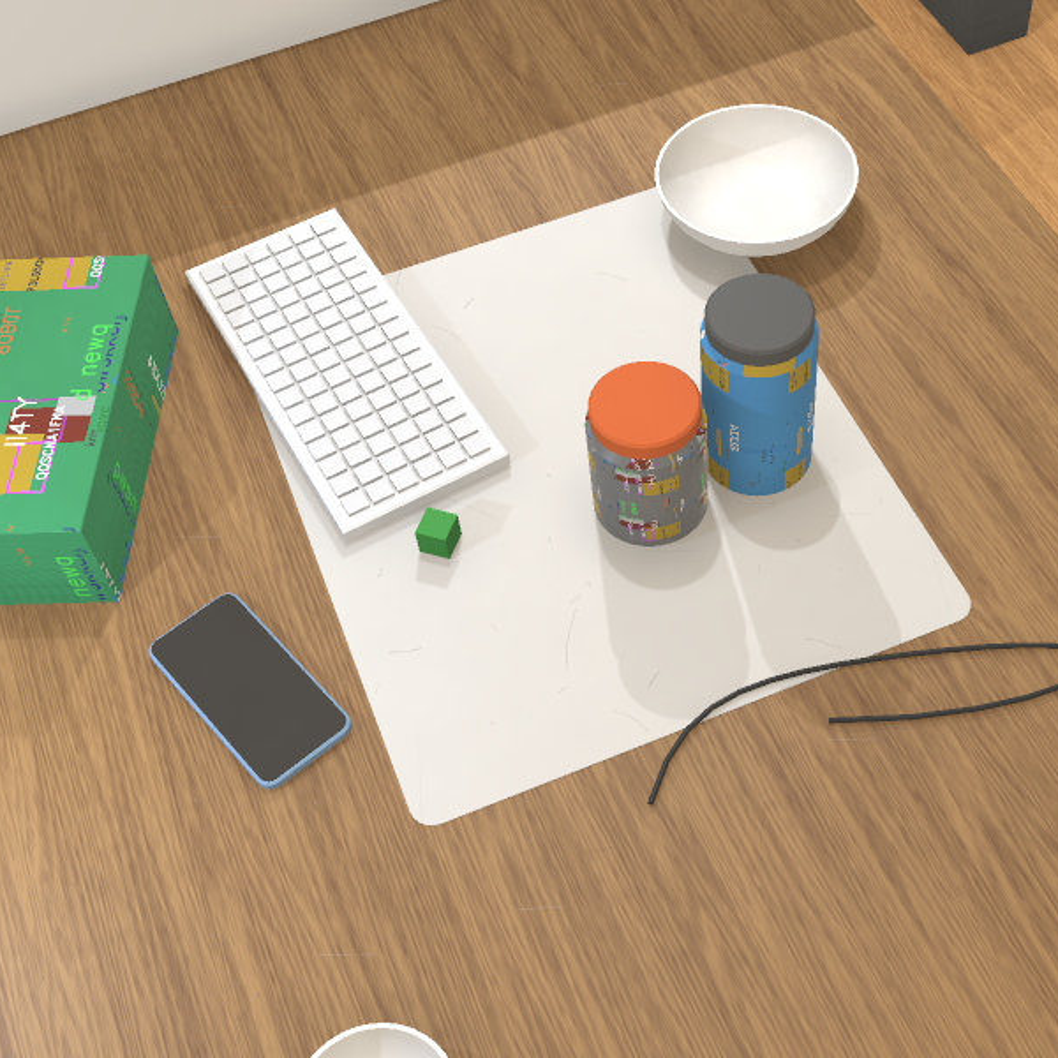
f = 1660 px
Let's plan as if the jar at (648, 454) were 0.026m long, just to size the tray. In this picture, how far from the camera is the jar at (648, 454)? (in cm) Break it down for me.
Real size ≈ 12.6 cm
Edge pixels: (644, 362), (649, 545)
Apparent size = √((649 − 644)² + (545 − 362)²) = 183 px
Distance from the camera = focal length × real size ÷ apparent size = 1660 × 12.6 ÷ 183 = 114.3 cm
